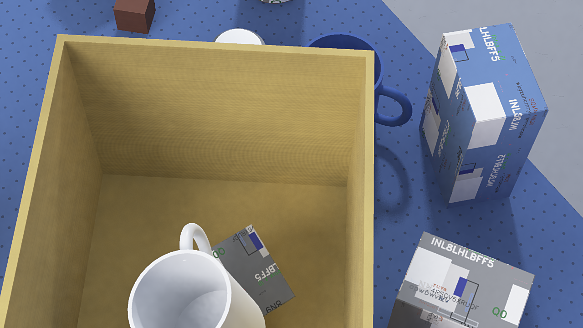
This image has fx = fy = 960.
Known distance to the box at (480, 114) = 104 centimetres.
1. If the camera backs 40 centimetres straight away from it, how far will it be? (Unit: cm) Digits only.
144
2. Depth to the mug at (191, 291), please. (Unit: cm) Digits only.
98
